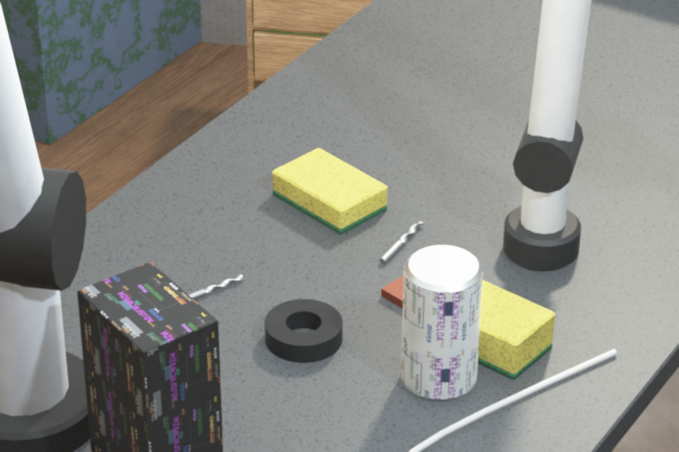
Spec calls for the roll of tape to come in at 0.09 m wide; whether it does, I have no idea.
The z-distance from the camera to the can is 1.61 m.
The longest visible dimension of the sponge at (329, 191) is 0.11 m.
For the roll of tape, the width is 0.07 m.
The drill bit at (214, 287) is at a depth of 1.79 m.
